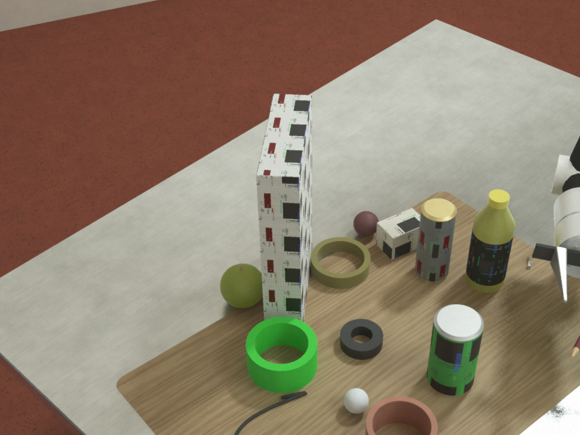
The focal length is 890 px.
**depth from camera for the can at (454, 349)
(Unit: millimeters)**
Its depth is about 1167 millimeters.

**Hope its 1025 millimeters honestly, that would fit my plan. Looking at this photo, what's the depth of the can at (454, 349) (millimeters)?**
I'd estimate 1167 millimeters.

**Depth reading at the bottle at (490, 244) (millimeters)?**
Estimated at 1319 millimeters.

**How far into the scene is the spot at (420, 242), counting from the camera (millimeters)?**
Approximately 1367 millimeters.

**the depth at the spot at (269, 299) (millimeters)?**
About 1278 millimeters.

